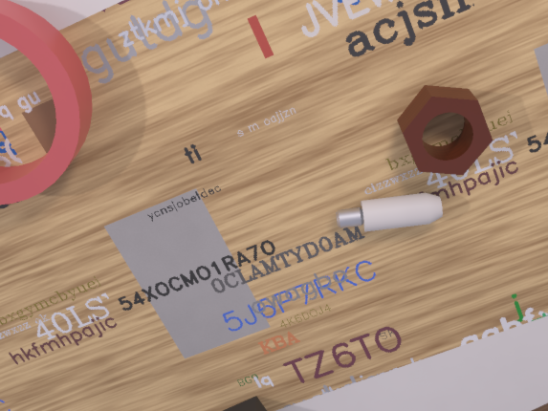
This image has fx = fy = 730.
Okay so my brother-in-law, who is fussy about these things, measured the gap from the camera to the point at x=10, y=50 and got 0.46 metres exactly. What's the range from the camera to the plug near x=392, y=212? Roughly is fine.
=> Depth: 0.48 metres.
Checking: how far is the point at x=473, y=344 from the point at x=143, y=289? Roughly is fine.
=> I get 0.25 metres.
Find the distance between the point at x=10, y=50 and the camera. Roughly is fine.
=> The camera is 0.46 metres from the point at x=10, y=50.
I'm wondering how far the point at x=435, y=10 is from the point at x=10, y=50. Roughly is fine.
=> It comes to 0.26 metres.
